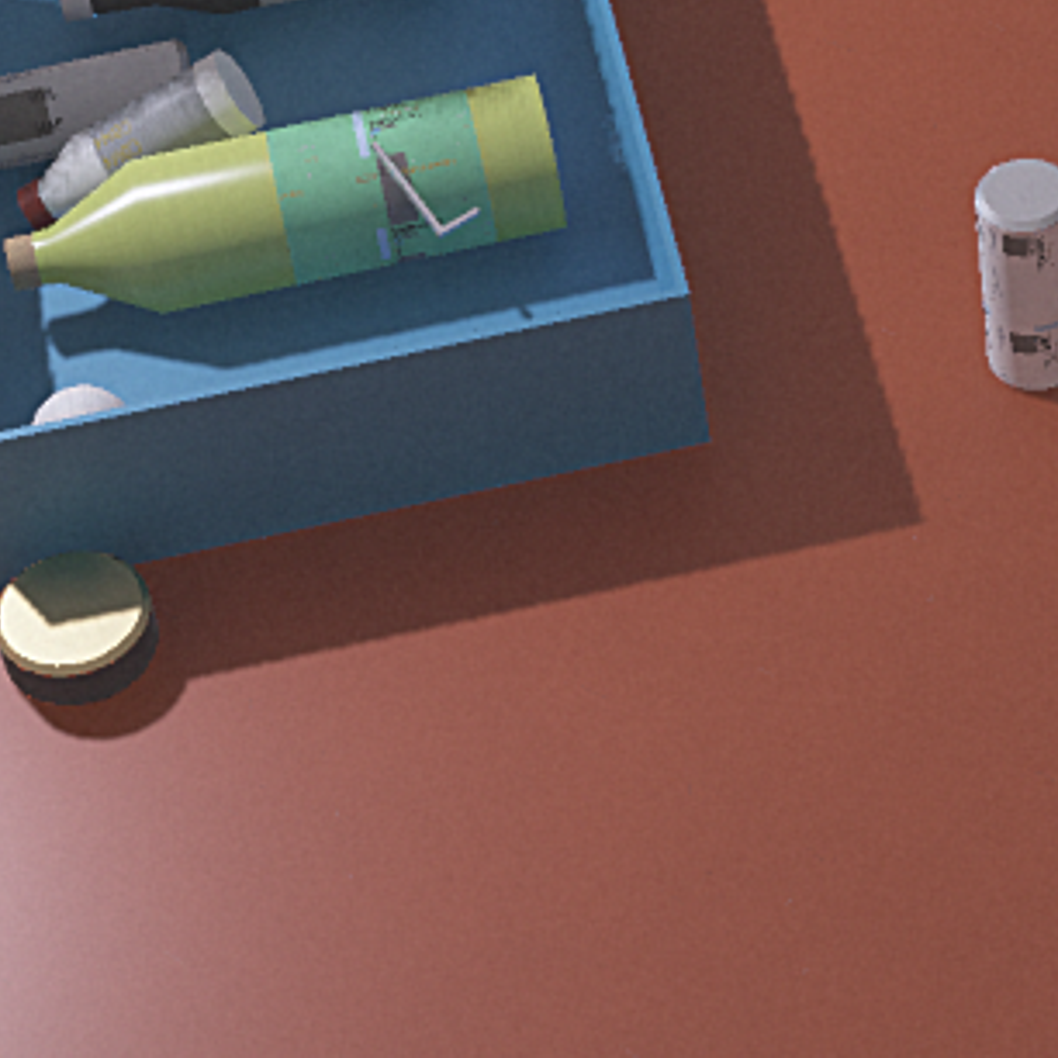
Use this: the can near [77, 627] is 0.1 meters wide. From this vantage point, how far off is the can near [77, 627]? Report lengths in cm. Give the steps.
True size = 10.0 cm (given)
Edge pixels: (1, 653), (152, 603)
Apparent size = √((152 − 1)² + (653 − 603)²) = 159 px
Focal length ≈ 5100 px
Depth = focal length × true size / apparent size = 5100 × 10.0 / 159 = 320.8 cm
